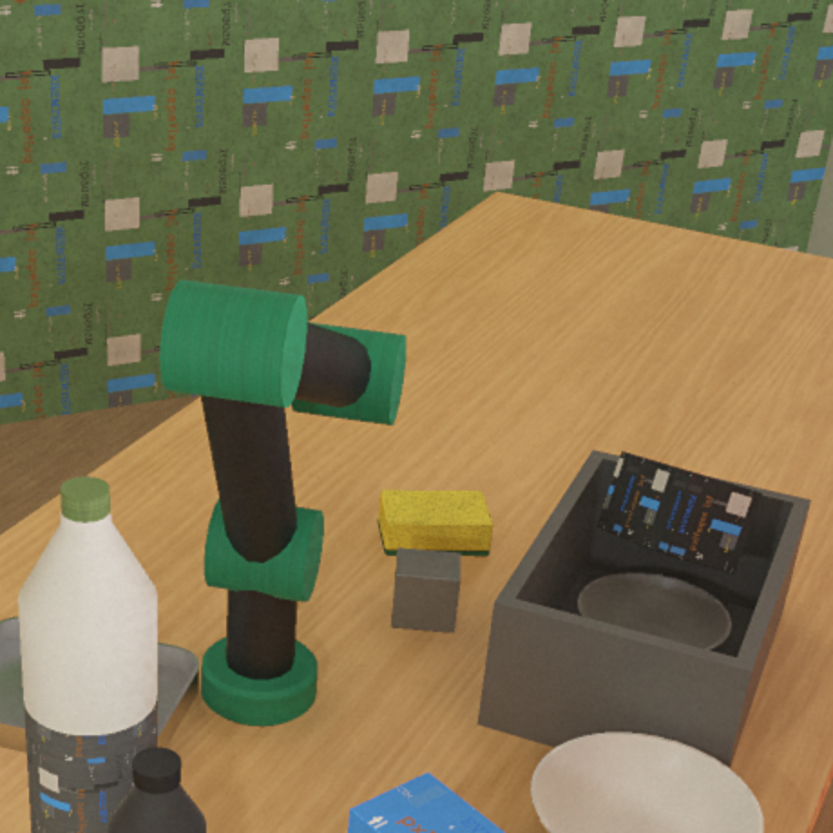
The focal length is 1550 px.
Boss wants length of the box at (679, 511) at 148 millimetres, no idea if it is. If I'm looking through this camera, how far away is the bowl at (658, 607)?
1411 millimetres

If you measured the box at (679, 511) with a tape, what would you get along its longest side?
131 millimetres

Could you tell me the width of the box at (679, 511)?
70 millimetres

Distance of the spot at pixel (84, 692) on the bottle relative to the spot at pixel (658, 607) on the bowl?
641 millimetres

